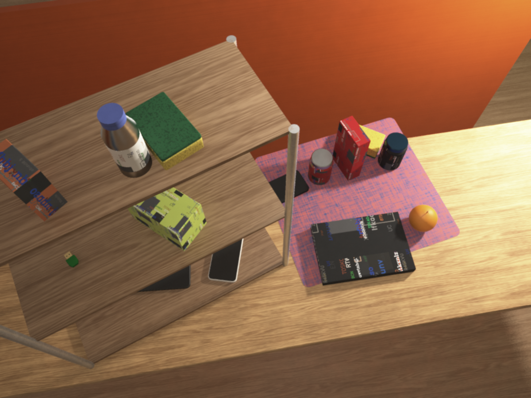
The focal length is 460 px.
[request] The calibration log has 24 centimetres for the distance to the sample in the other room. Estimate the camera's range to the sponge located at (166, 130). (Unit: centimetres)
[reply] 61.2
